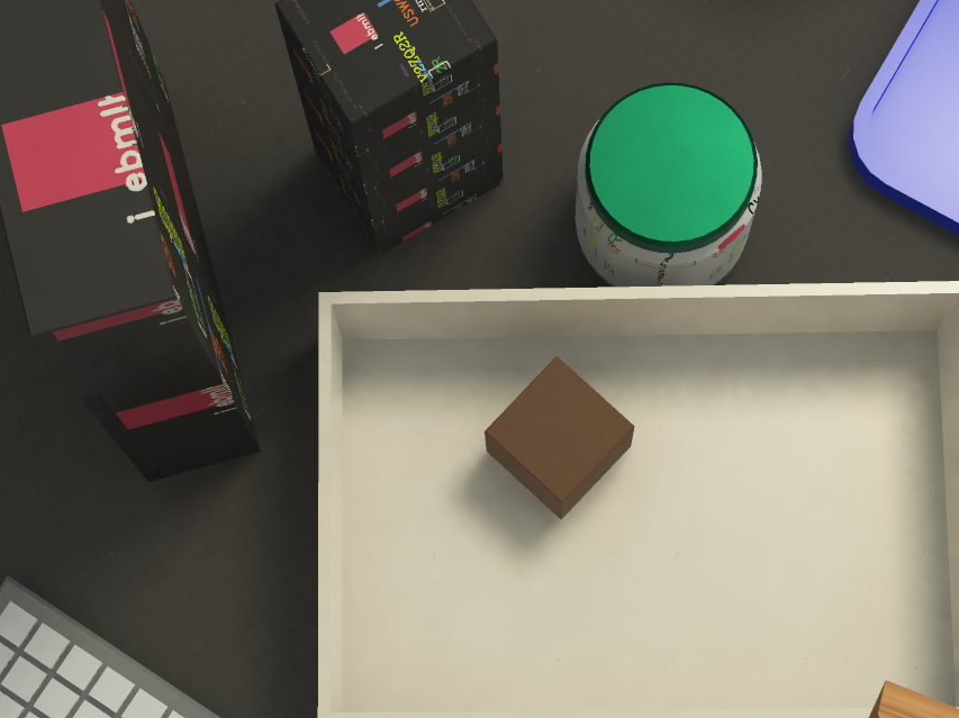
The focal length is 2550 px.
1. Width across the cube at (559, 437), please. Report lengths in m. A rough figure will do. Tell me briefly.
Maybe 0.05 meters.
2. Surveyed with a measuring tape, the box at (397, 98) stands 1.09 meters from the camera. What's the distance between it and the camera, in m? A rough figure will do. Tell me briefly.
That's 1.09 meters.
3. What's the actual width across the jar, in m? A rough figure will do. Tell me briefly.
0.09 meters wide.
